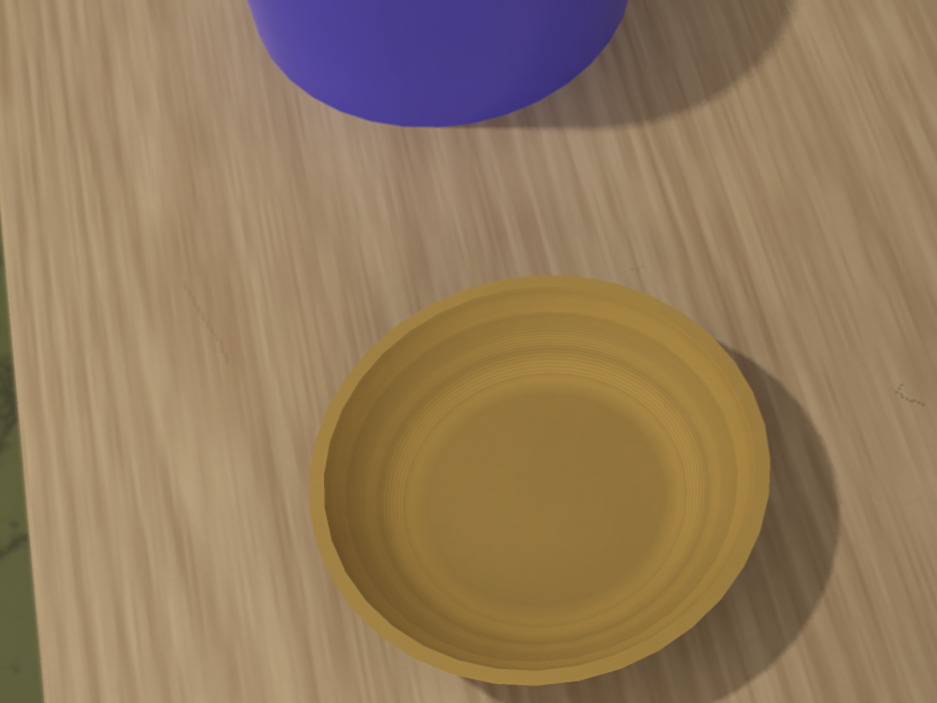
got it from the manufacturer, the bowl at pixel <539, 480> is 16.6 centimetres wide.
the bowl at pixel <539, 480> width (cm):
16.6
